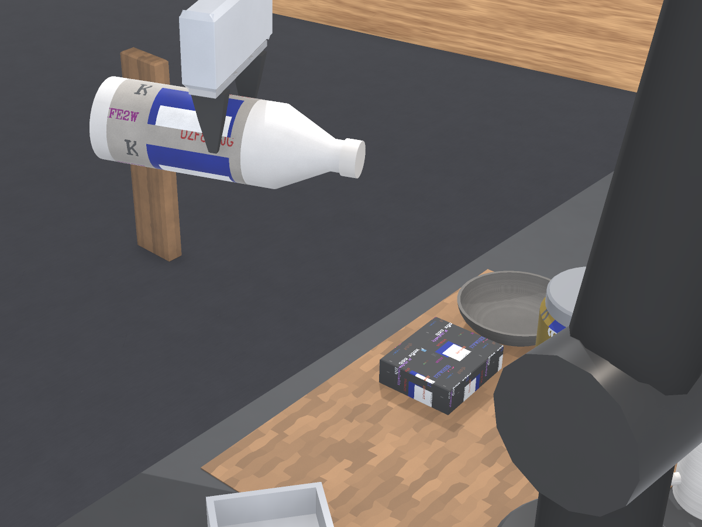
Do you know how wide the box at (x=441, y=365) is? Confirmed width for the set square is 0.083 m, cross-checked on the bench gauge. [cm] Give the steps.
Distance from the camera ≈ 105.3 cm
Endpoints: (400, 344), (483, 383)
Size in pixels = √((483 − 400)² + (383 − 344)²) = 92 px
Focal length ≈ 1180 px
True size = distance from the camera × size in pixels ÷ focal length = 105.3 × 92 ÷ 1180 = 8.2 cm
